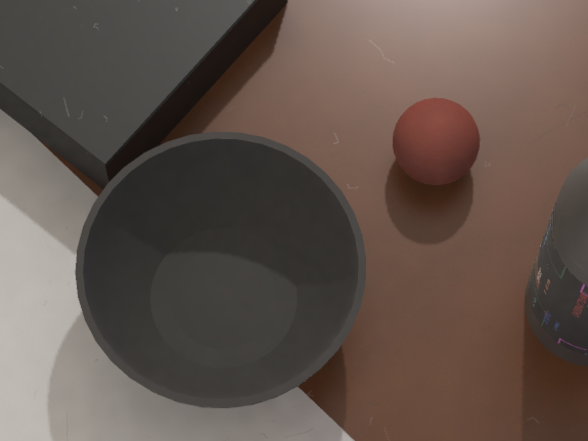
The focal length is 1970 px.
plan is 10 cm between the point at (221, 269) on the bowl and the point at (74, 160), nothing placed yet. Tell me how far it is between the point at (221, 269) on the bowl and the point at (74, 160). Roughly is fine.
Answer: Approximately 8 cm.
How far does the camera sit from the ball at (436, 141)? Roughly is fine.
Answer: Approximately 78 cm.
